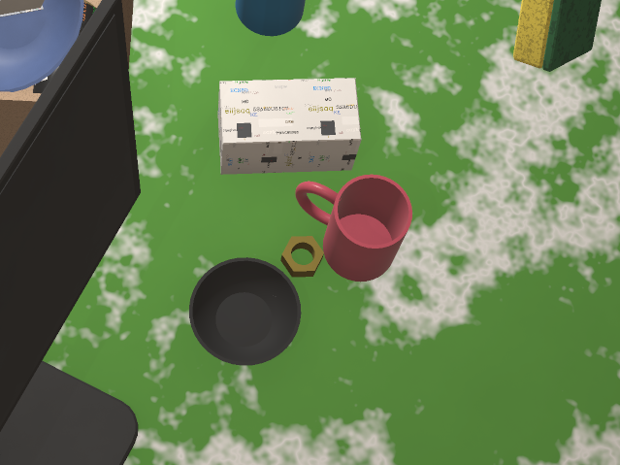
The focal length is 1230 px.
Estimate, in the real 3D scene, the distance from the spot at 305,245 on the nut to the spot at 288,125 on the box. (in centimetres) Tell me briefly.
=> Somewhere around 10.7 centimeters.
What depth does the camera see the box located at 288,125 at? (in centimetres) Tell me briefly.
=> Somewhere near 105.4 centimeters.
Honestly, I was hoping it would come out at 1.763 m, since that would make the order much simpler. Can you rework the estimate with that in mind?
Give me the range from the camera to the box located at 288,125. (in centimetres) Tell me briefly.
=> Estimated at 105.4 centimeters.
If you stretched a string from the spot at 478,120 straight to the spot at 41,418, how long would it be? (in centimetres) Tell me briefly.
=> It's about 47.8 centimeters.
